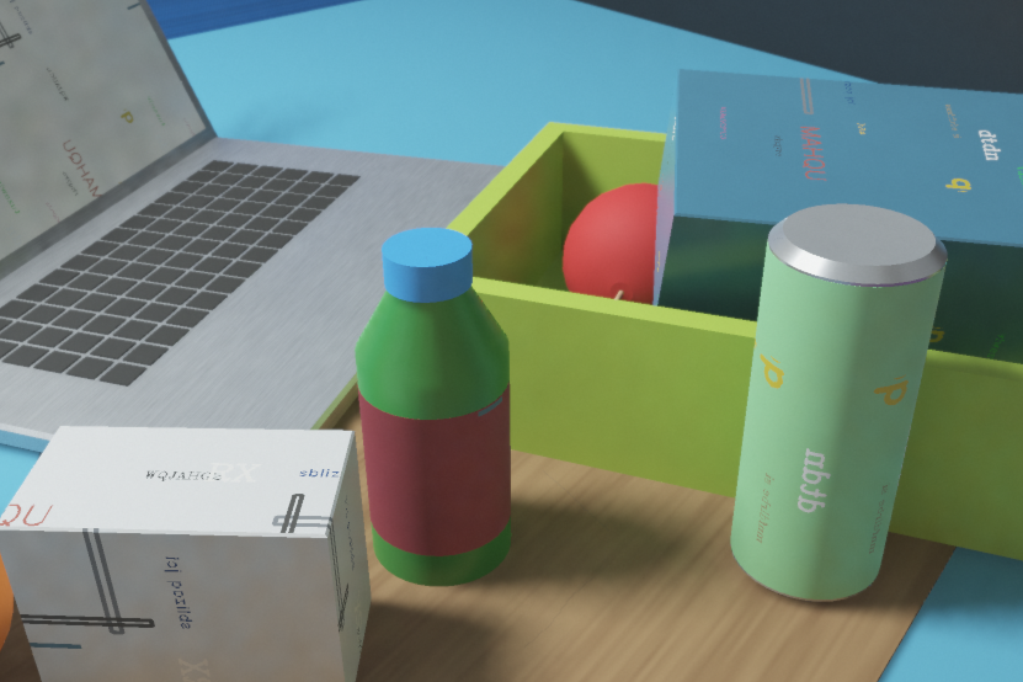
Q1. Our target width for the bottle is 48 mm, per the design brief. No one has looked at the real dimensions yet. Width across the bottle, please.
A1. 51 mm

